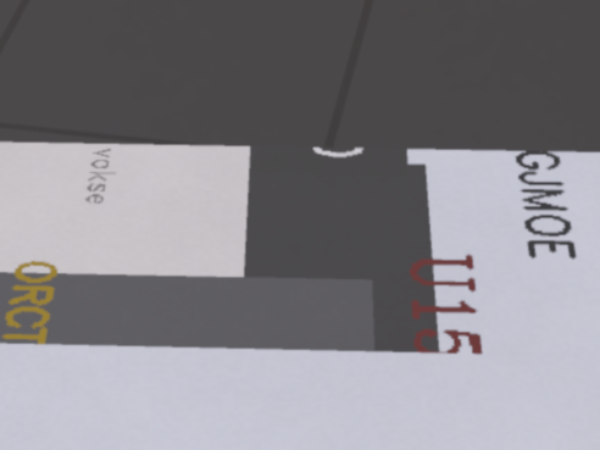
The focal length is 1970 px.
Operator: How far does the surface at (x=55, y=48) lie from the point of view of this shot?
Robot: 11.5 inches
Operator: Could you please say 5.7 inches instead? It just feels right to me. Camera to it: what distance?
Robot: 11.5 inches
